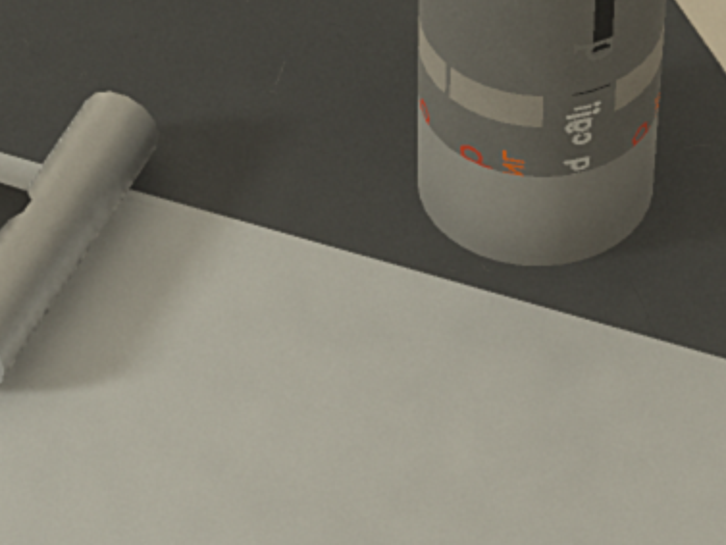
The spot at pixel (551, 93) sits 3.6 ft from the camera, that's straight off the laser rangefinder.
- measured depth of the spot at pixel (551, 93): 3.6 ft
